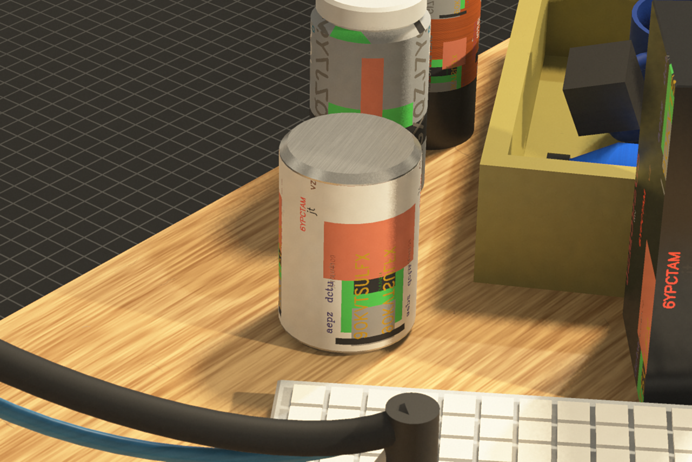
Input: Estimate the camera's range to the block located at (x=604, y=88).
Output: 1307 millimeters
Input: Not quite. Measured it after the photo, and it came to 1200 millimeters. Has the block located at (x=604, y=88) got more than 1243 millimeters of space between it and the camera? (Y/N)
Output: N
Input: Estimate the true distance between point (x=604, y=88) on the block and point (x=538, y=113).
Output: 134 millimeters
